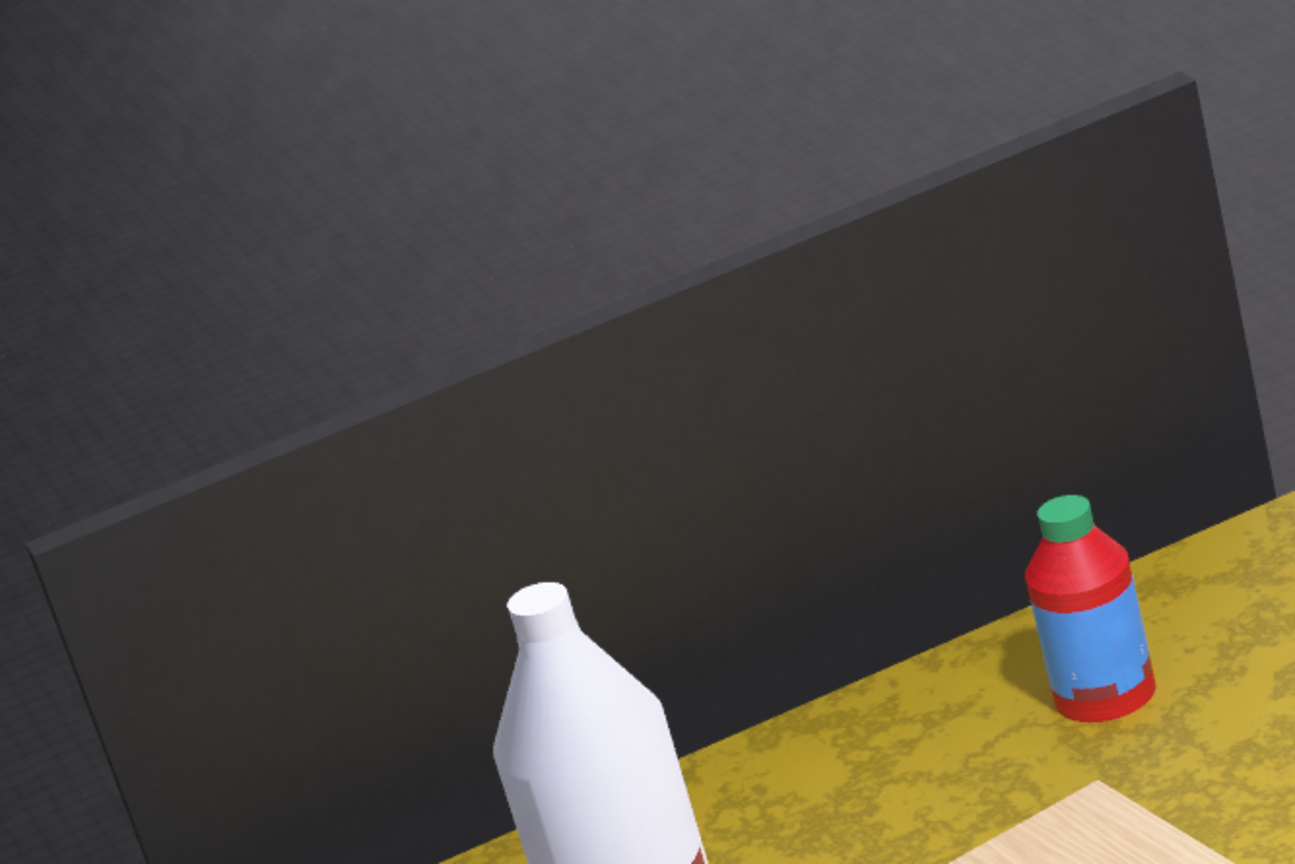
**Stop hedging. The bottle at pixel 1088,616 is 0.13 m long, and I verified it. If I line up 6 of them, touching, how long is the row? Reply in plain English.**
It works out to 0.78 m.

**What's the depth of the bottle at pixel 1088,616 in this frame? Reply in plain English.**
That's 2.38 m.

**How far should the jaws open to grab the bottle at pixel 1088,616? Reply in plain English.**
0.06 m

